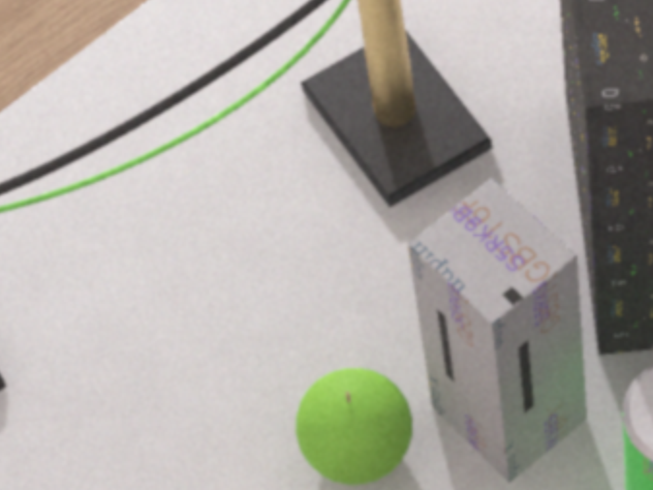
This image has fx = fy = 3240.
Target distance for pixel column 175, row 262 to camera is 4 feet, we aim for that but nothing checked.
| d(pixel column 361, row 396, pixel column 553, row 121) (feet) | 1 |
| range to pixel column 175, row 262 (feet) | 7 |
